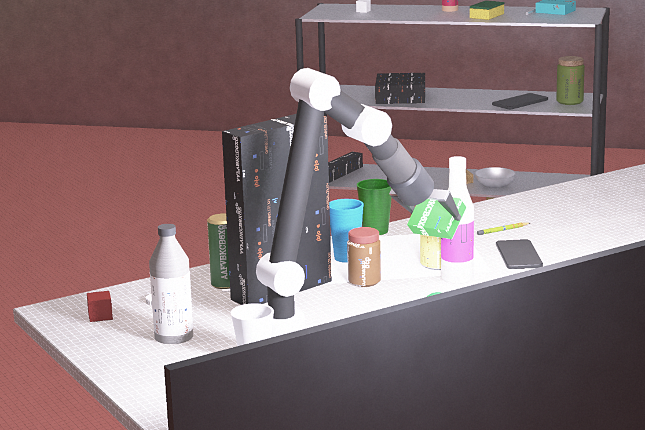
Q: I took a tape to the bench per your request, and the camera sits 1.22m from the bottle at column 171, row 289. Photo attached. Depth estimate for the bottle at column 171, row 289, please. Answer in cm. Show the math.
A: Depth ≈ 122.0 cm (given)
There's nothing to calculate: the depth is 122.0 cm.
